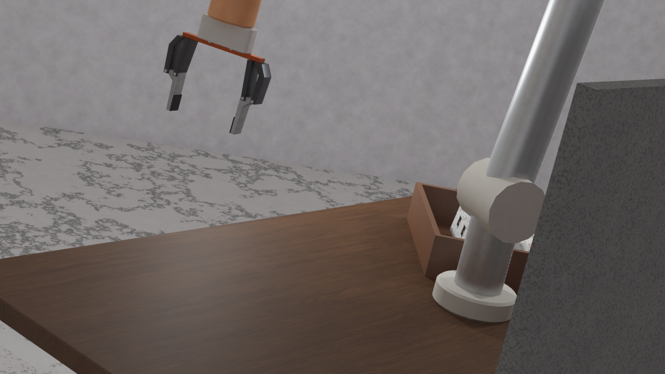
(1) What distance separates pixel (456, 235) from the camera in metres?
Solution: 2.34 m.
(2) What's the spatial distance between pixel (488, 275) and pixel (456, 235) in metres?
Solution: 0.32 m.
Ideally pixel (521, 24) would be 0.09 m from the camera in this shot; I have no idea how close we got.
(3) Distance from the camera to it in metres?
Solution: 5.68 m.
